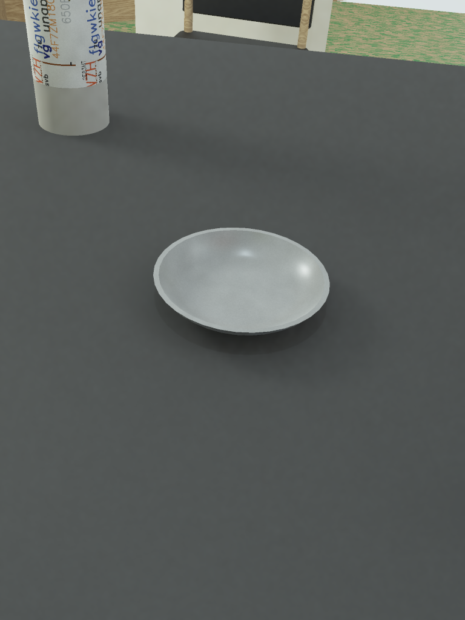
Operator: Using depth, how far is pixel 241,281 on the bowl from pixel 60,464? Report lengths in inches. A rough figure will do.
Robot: 6
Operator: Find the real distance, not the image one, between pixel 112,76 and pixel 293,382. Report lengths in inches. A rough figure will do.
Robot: 18
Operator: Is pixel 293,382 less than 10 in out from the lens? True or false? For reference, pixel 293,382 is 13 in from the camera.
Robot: false
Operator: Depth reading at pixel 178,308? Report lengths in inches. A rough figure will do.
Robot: 13
